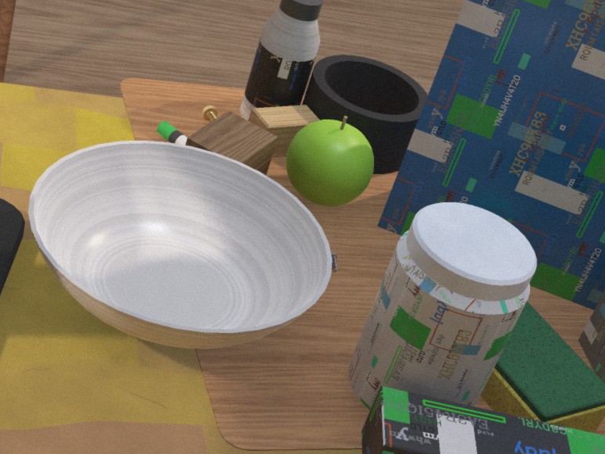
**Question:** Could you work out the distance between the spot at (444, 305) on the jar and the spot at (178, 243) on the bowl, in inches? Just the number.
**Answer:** 8.2

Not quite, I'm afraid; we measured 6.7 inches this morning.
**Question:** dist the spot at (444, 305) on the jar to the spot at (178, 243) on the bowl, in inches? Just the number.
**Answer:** 6.7

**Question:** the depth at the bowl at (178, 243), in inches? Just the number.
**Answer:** 25.7

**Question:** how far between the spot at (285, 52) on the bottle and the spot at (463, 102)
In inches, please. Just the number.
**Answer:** 5.1

